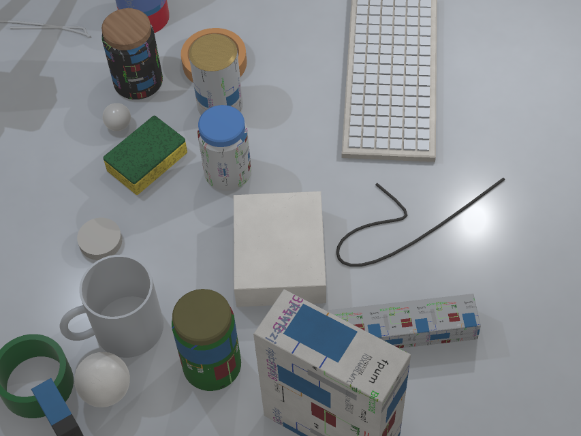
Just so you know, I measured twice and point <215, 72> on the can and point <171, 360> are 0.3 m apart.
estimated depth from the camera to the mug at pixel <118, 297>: 1.1 m
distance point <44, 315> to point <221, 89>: 0.3 m
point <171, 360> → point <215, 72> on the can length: 0.3 m
